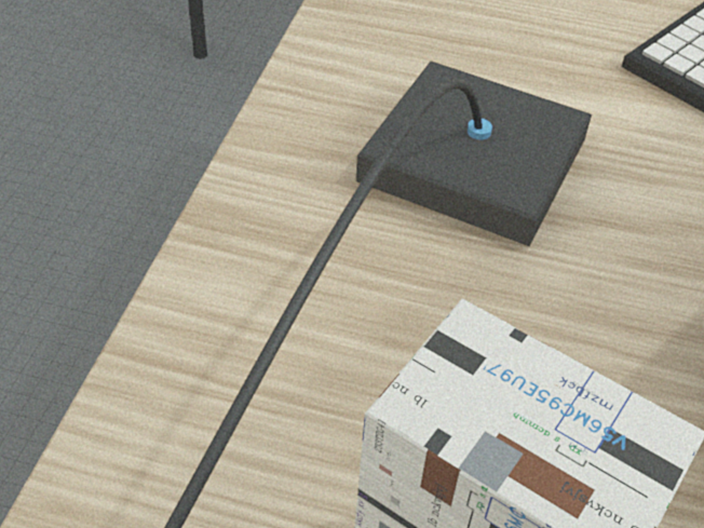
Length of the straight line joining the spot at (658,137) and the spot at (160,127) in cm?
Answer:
122.2 cm
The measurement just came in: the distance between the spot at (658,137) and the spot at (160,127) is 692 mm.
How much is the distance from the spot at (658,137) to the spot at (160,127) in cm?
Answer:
69.2 cm
